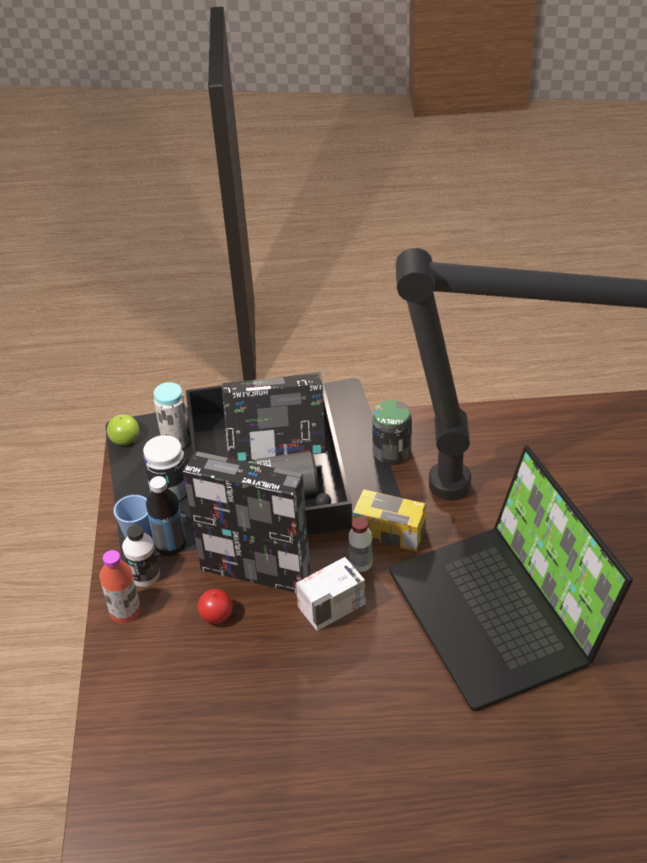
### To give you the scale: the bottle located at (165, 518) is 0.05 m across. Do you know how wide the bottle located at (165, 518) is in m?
0.05 m wide.

